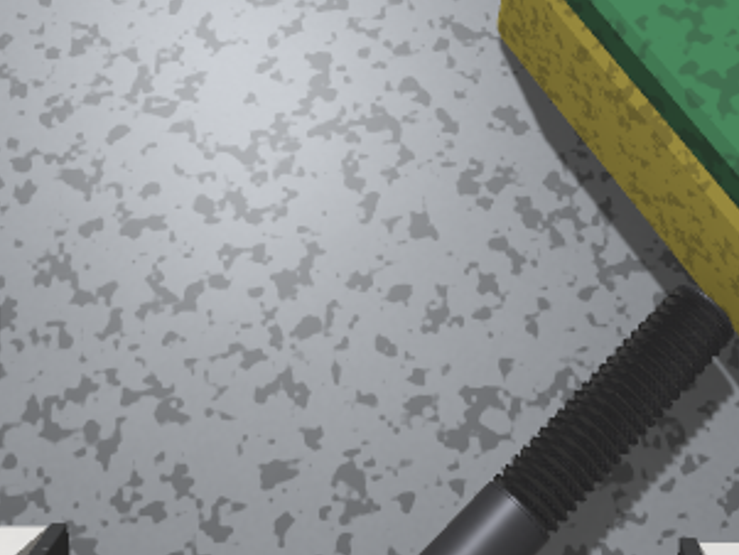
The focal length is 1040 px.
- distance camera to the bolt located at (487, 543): 0.096 m
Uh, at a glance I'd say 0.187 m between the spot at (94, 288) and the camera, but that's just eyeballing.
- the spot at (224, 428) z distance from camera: 0.11 m
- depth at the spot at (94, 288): 0.115 m
